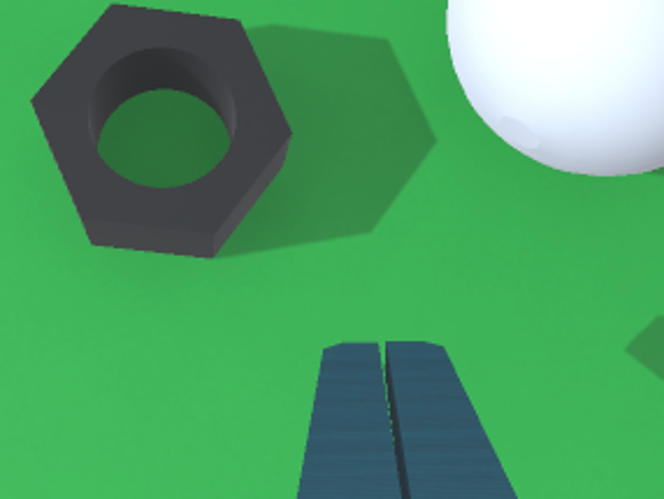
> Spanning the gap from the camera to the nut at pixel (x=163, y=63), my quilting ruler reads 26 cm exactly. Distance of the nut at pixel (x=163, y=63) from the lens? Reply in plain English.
Depth: 26 cm.
